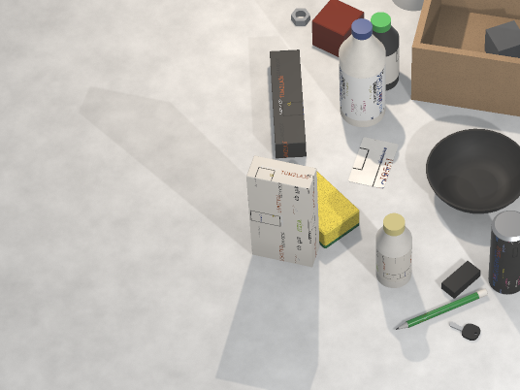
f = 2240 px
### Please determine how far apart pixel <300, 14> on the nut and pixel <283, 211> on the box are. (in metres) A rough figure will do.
0.5m

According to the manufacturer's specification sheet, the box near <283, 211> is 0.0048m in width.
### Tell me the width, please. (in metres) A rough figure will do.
About 0.1m, going by the photo. Is 0.0048m a typo?

